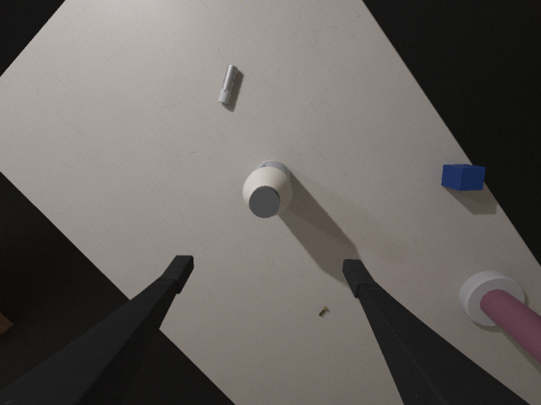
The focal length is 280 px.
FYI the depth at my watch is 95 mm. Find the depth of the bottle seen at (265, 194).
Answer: 265 mm
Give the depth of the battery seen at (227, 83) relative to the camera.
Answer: 380 mm
